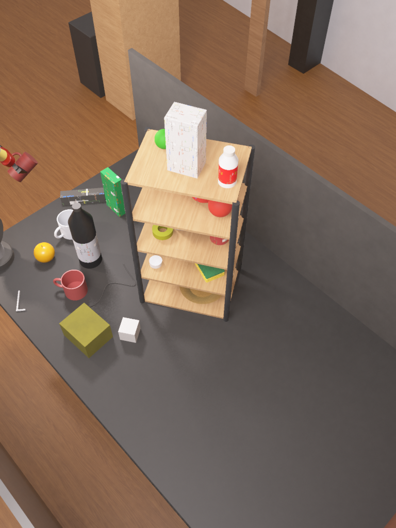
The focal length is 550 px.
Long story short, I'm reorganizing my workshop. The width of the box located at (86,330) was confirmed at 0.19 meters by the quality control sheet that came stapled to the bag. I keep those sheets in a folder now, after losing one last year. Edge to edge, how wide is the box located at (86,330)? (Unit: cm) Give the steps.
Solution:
Real span = 19.0 cm, as given
No estimate is needed, so the answer is 19.0 cm.
